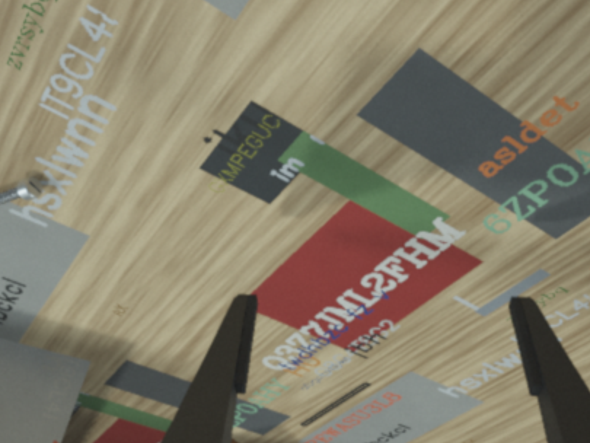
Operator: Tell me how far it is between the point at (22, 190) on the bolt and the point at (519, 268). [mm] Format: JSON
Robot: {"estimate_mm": 138}
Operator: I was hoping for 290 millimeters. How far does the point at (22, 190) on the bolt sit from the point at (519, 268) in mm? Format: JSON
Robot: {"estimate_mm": 138}
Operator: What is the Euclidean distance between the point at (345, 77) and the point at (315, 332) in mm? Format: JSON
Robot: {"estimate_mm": 101}
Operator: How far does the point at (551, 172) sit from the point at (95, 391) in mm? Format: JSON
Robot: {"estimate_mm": 189}
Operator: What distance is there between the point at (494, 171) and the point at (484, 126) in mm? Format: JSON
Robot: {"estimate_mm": 15}
